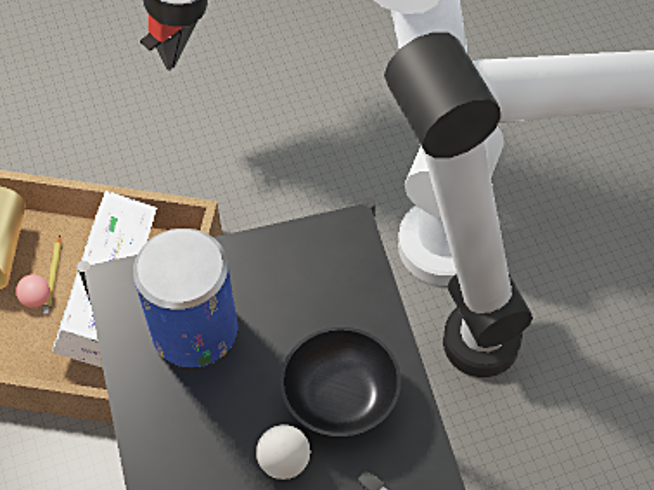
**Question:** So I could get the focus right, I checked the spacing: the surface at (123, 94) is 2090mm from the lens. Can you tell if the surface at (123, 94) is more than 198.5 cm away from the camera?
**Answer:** Yes.

